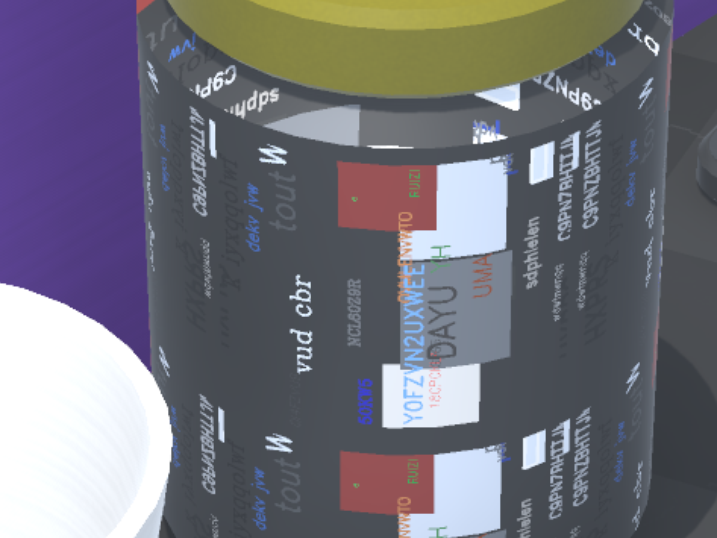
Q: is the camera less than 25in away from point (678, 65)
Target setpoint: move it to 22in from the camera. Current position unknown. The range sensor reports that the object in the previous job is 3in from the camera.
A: No
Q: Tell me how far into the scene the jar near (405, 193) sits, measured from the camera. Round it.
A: 23in
